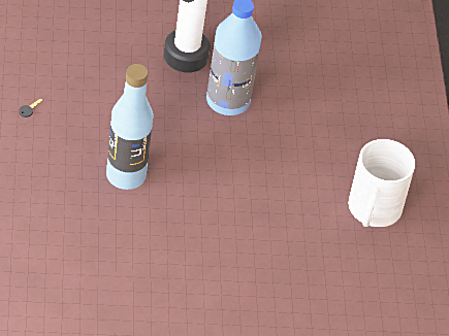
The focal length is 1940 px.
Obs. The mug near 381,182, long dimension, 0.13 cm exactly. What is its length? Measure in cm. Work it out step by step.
0.13 cm can't be right, so I'll go by the picture.
Depth ≈ 284.0 cm
Opposite edges: (370, 225), (392, 140)
Size in the image = √((392 - 370)² + (225 - 140)²) = 88 px
Real size = depth × size in the image / focal length = 284.0 × 88 / 1940 = 12.9 cm
